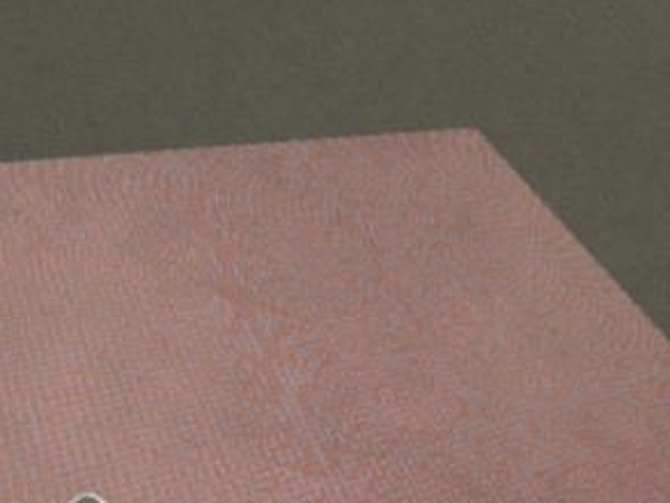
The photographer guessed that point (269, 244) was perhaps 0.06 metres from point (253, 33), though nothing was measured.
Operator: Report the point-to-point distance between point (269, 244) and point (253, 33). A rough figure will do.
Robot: 1.98 metres
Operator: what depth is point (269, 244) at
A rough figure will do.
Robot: 0.82 metres
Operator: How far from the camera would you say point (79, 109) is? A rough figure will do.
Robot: 2.12 metres
